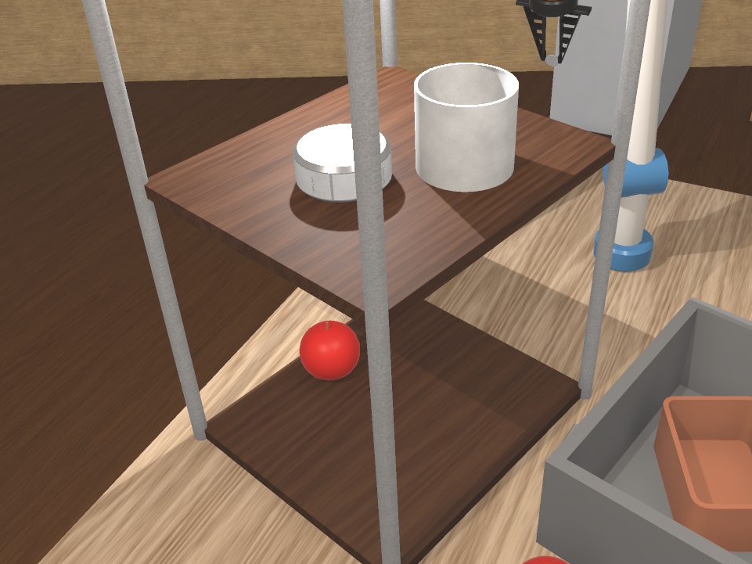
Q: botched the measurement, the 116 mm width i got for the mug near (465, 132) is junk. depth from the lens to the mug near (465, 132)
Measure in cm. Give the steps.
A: Real size ≈ 8.5 cm
Opposite edges: (415, 127), (516, 127)
Apparent size = 516 - 415 = 101 px
Focal length ≈ 840 px
Distance from the camera = focal length · real size / apparent size = 840 · 8.5 / 101 = 70.7 cm
